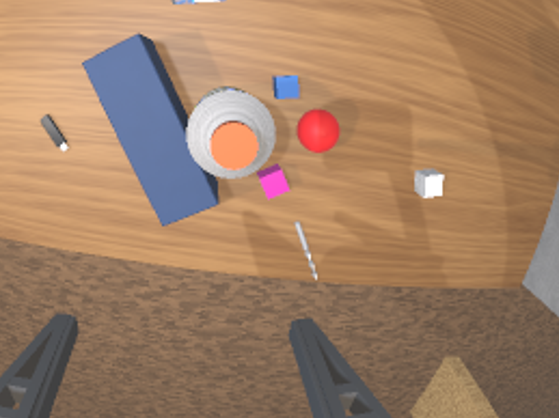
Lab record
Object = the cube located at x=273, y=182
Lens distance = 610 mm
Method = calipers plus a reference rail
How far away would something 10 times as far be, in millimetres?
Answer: 6100 mm
